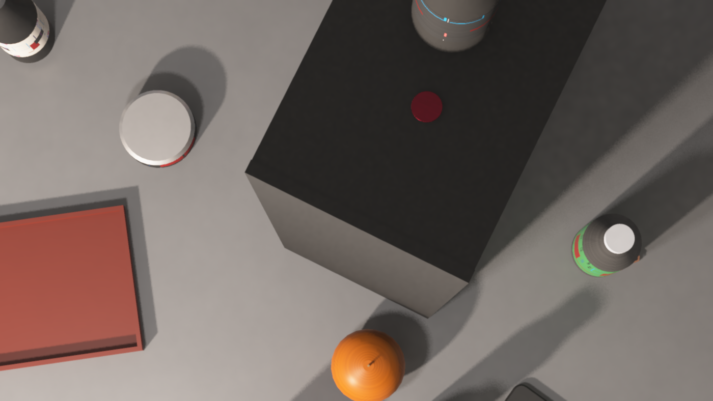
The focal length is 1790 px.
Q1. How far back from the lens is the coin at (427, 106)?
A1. 1.3 meters

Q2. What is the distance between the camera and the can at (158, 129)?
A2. 2.01 meters

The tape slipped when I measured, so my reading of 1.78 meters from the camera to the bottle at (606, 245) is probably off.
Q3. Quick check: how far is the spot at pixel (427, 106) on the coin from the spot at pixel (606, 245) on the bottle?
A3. 0.61 meters

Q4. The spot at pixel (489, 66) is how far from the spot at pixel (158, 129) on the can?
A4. 0.77 meters

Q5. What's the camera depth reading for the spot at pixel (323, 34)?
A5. 1.31 meters

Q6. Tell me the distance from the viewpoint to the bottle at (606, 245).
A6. 1.87 meters

